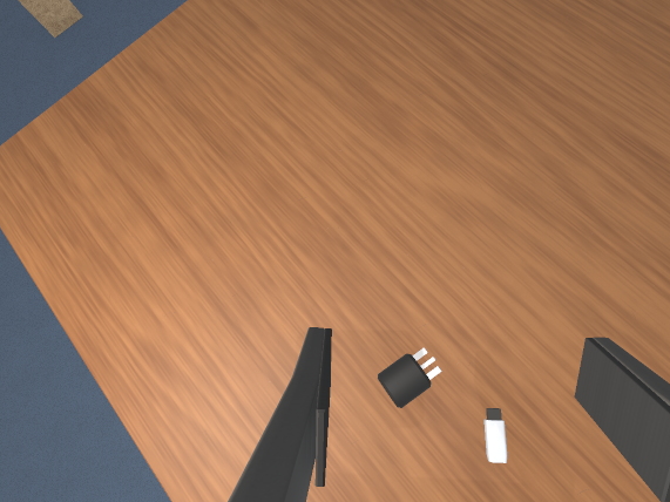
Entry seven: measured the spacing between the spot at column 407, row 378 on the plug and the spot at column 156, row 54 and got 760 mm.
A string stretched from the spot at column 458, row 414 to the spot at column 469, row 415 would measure 16 mm.
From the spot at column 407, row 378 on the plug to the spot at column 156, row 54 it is 760 mm.
